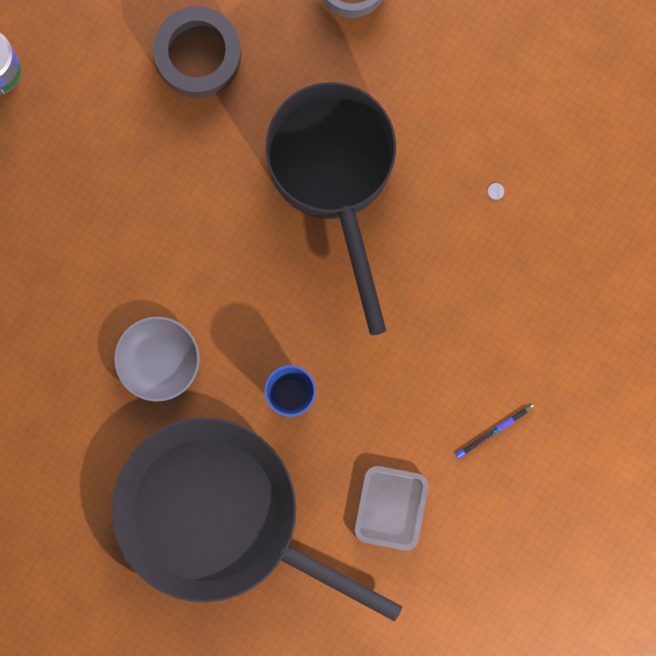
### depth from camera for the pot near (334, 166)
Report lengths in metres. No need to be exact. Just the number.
3.5

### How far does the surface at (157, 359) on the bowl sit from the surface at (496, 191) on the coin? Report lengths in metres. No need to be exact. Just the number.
0.5

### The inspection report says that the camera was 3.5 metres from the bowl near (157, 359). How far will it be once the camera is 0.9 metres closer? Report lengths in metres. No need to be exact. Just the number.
2.6

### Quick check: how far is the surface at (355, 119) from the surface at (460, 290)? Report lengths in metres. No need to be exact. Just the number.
0.3

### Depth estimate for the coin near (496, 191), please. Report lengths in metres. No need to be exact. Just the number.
3.5

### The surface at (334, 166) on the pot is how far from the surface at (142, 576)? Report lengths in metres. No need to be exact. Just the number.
0.6

